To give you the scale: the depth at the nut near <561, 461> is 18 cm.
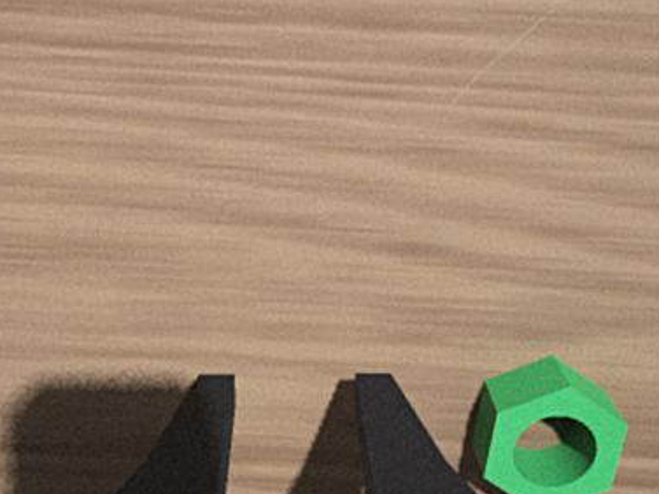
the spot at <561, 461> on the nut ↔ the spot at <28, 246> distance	12 cm.
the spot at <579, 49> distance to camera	16 cm.
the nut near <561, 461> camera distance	18 cm.
